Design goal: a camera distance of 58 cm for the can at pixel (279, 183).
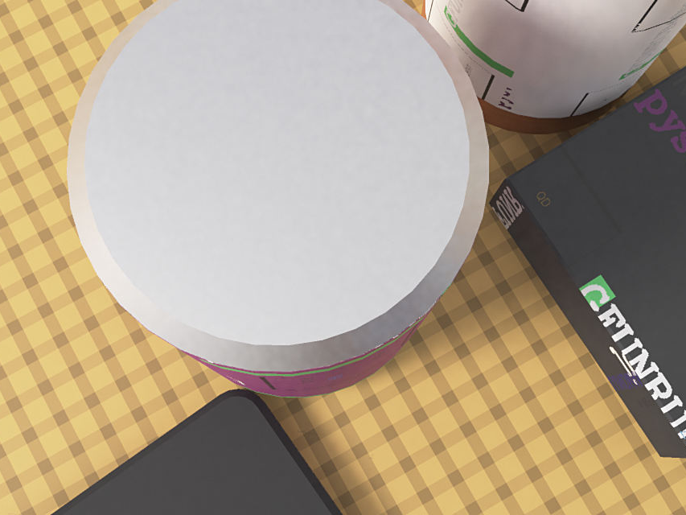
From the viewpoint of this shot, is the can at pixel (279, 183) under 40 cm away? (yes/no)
yes

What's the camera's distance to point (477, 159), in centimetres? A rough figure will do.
18 cm

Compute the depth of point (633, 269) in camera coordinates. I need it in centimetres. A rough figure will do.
26 cm

